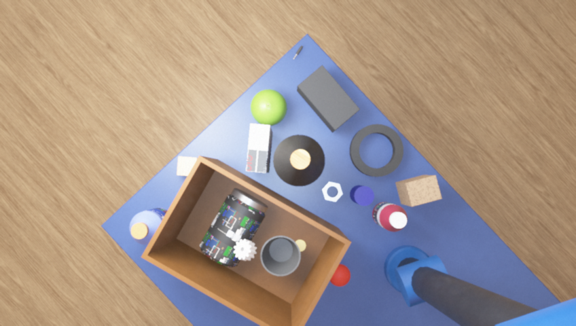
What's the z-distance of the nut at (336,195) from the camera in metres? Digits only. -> 1.035
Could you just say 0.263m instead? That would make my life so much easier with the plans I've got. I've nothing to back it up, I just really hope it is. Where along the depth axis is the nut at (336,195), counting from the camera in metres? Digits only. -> 1.035
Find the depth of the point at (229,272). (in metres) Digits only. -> 1.023
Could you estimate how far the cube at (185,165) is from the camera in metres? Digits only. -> 1.018
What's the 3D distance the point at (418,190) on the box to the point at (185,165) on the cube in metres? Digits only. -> 0.478
